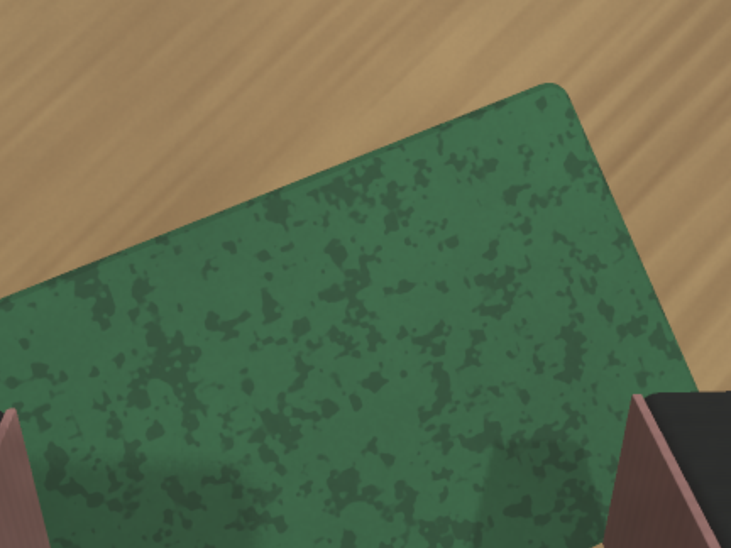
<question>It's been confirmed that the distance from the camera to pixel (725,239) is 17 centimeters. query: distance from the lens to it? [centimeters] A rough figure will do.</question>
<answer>17</answer>
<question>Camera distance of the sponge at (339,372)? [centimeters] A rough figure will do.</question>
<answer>12</answer>
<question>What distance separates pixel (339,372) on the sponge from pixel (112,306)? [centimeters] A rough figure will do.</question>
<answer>3</answer>
